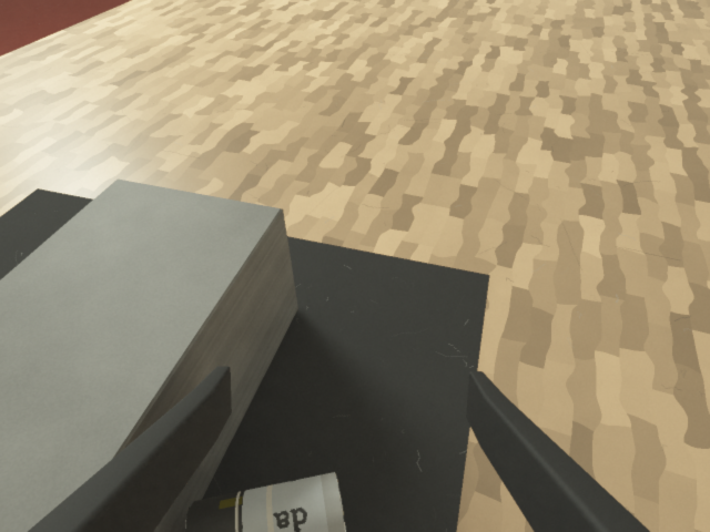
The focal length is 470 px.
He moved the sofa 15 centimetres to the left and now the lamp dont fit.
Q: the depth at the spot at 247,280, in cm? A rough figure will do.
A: 18
